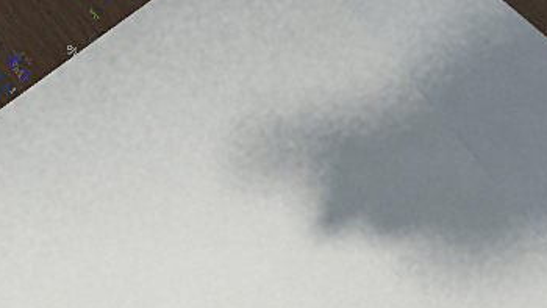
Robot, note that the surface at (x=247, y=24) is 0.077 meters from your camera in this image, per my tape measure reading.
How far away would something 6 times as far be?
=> 0.462 meters
